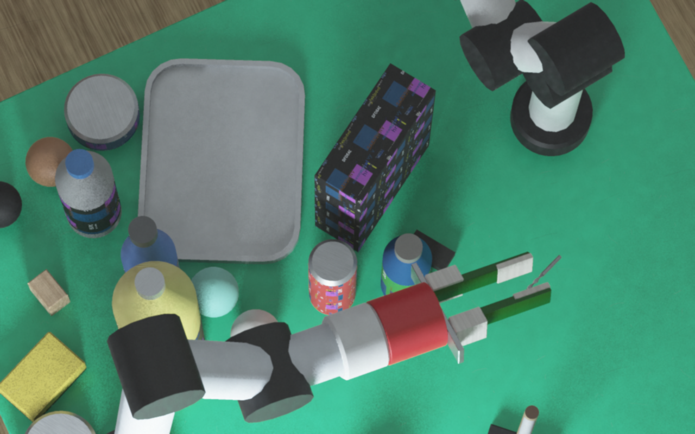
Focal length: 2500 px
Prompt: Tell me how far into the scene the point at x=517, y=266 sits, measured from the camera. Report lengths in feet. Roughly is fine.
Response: 8 feet

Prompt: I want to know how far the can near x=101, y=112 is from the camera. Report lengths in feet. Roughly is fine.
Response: 9 feet

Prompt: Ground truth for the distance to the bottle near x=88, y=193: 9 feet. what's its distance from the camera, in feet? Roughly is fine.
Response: 9 feet

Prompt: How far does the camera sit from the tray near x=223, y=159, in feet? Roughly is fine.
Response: 10 feet

